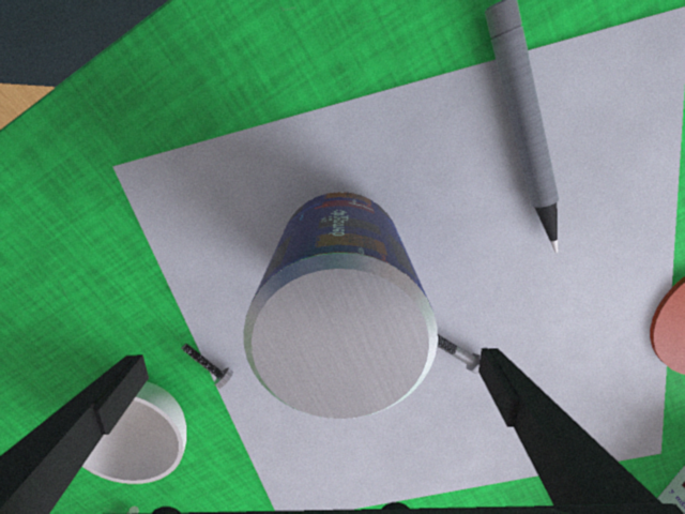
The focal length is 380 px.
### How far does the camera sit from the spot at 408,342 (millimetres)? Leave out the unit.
141

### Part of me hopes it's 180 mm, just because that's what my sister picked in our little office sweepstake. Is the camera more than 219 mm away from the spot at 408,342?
No

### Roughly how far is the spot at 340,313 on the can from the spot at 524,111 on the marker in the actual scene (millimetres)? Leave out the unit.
151

